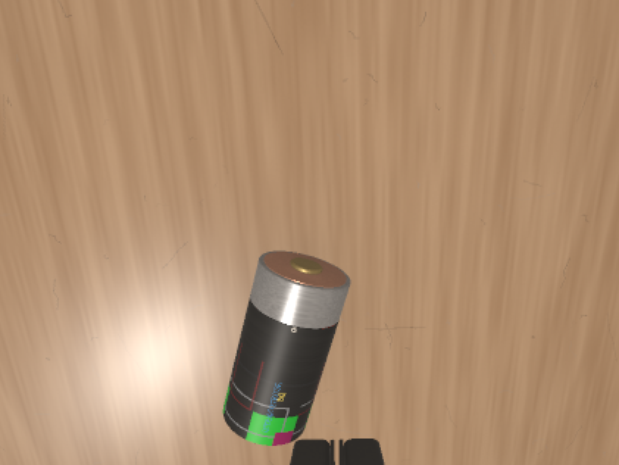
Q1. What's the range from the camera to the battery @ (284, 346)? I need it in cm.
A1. Estimated at 11 cm.

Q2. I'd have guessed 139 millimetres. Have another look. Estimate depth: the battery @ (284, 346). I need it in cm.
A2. Looks like 11 cm.

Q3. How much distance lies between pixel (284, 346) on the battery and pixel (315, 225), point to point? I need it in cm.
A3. Estimated: 3.7 cm.

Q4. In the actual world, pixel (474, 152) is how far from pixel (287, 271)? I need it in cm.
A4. 6.3 cm

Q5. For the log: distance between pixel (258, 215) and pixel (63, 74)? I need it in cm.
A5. It comes to 6.1 cm.

